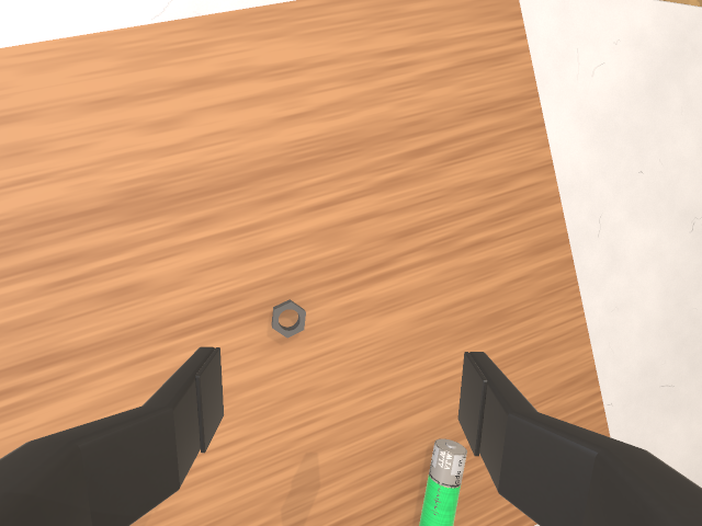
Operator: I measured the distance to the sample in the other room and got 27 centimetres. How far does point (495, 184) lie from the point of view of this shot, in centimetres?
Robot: 23.1 cm
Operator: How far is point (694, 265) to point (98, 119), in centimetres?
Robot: 37.5 cm
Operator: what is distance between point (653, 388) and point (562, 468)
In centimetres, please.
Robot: 26.8 cm
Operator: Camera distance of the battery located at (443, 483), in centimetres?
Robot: 21.6 cm
